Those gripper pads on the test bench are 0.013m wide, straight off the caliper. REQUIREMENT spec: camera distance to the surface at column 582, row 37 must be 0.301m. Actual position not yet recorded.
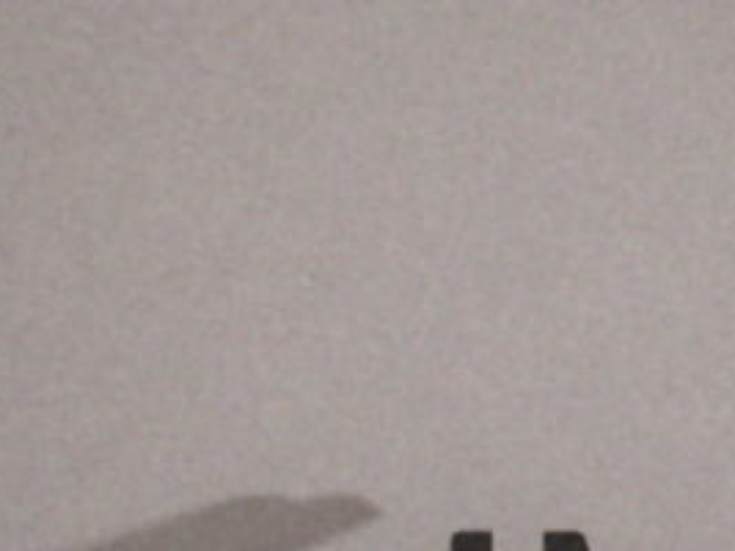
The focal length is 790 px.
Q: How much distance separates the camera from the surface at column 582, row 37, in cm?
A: 15.6 cm.
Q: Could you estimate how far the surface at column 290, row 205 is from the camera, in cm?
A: 15.4 cm.
